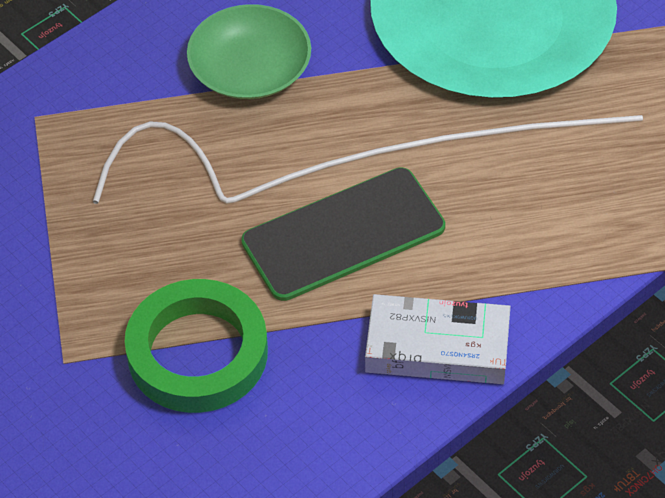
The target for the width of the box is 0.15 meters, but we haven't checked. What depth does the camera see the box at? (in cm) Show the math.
Real size ≈ 6.5 cm
Opposite edges: (434, 377), (440, 299)
Size in the image = √((440 - 434)² + (377 - 299)²) = 78 px
Focal length ≈ 2050 px
Depth = focal length · real size / size in the image = 2050 · 6.5 / 78 = 170.8 cm
